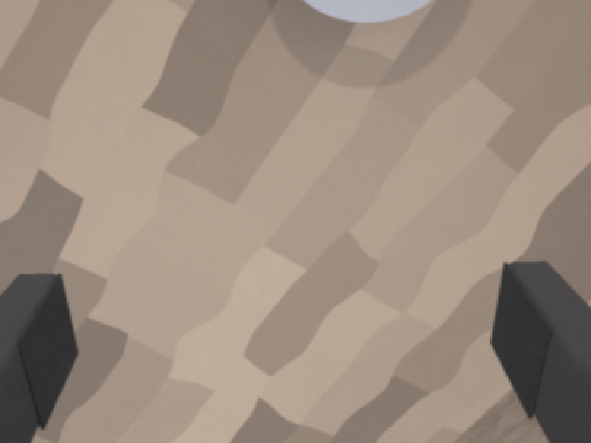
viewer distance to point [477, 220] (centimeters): 40.3
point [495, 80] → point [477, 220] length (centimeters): 9
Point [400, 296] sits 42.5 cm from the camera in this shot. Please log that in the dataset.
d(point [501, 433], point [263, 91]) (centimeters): 155.2
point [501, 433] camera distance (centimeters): 164.6
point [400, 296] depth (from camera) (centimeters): 42.5
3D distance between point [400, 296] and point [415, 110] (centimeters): 13
